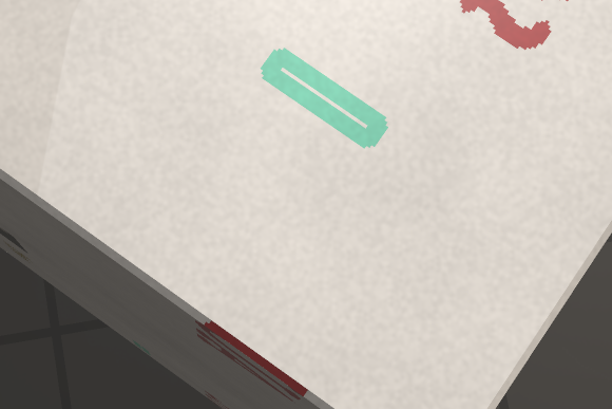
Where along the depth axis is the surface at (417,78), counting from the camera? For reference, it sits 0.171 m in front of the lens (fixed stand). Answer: 0.171 m
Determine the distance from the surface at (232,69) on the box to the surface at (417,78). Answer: about 0.021 m
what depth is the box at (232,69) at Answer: about 0.17 m
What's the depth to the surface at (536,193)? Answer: about 0.169 m
